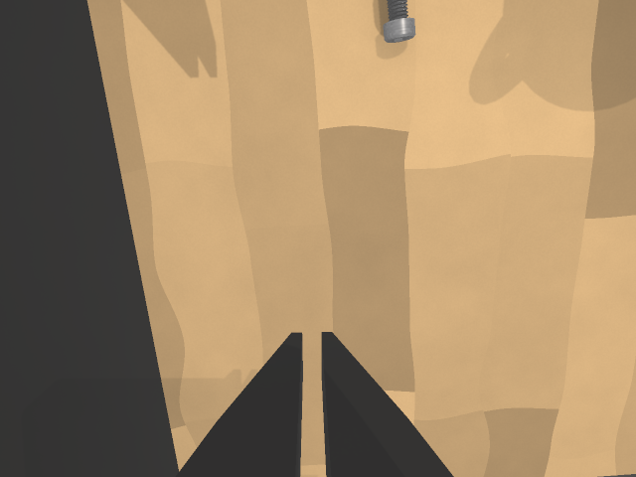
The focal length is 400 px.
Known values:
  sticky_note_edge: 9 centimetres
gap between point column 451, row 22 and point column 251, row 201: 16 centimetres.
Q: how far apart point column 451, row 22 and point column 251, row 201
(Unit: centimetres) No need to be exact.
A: 16 centimetres
